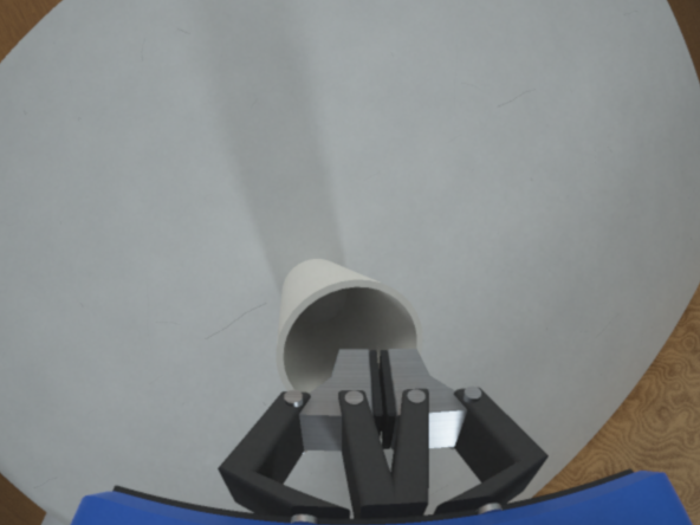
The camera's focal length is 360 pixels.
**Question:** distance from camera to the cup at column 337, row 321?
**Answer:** 0.23 m, roughly.

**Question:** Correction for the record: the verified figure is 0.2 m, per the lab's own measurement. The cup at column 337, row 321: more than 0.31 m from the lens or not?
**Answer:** no

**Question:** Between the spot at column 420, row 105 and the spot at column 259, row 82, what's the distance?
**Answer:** I get 0.09 m.

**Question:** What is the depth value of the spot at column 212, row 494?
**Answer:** It's 0.21 m away.

